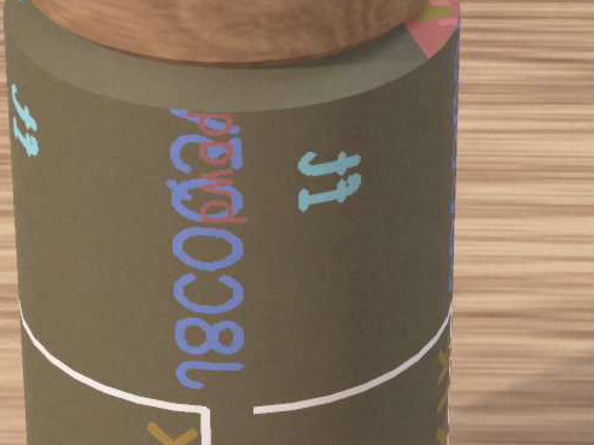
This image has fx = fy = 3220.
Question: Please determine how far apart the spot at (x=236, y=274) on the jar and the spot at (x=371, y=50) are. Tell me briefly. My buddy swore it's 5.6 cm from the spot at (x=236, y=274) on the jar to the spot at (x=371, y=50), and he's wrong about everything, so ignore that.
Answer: They're about 4.1 cm apart.

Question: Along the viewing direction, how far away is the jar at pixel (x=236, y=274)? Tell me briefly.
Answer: I'd say 50.6 cm.

